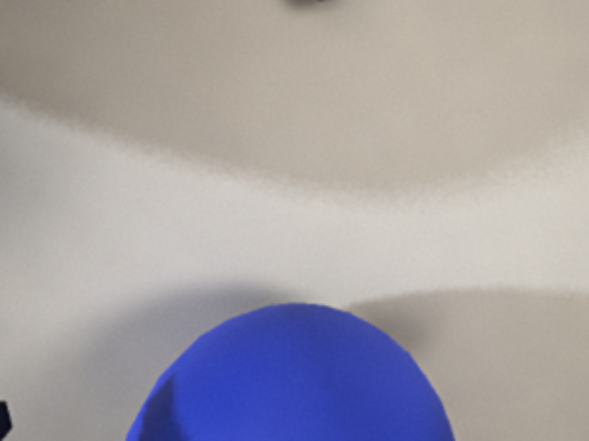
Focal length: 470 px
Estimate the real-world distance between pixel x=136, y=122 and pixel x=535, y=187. 9.6 cm.
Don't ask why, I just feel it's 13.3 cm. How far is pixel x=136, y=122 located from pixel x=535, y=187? 9.6 cm.
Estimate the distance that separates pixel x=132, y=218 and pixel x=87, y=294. 2.6 cm.
